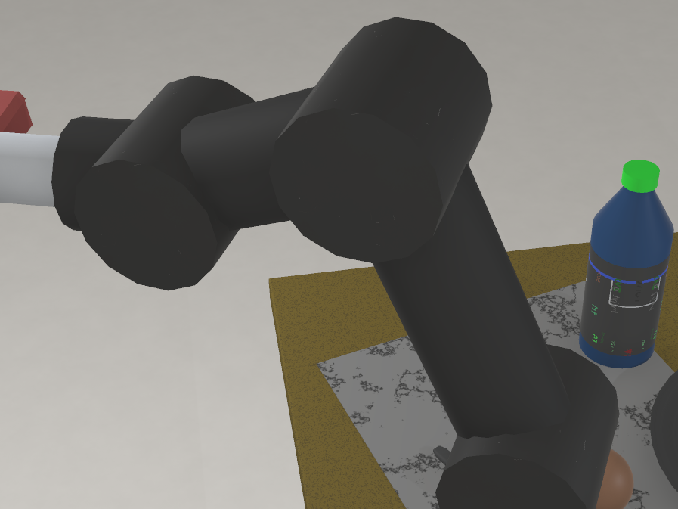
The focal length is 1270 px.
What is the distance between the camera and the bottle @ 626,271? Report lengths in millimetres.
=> 1070 mm.
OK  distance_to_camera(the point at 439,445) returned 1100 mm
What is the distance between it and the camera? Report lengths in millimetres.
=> According to the information above, 1100 mm.
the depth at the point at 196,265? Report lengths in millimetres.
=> That's 786 mm.
